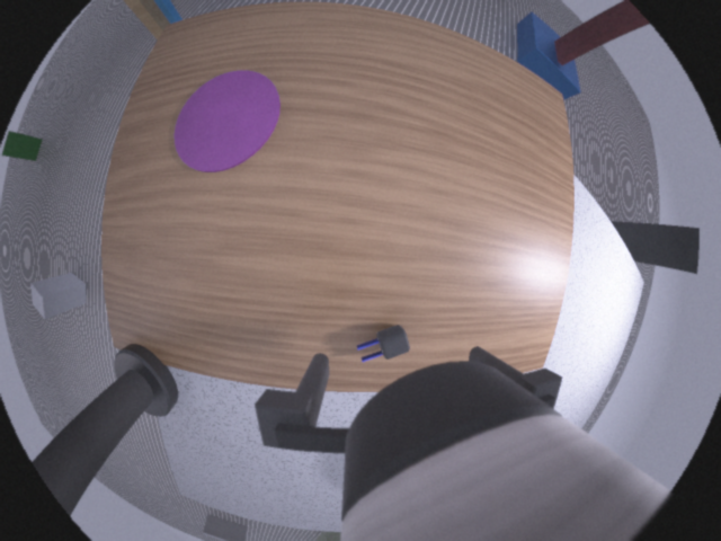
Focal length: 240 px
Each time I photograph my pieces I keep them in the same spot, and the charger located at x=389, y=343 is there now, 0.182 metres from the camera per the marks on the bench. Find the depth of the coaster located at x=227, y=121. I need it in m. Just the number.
0.151
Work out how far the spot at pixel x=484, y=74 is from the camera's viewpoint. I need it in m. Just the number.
0.177
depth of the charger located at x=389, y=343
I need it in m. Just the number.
0.182
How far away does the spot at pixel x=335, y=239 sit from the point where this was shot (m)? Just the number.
0.185
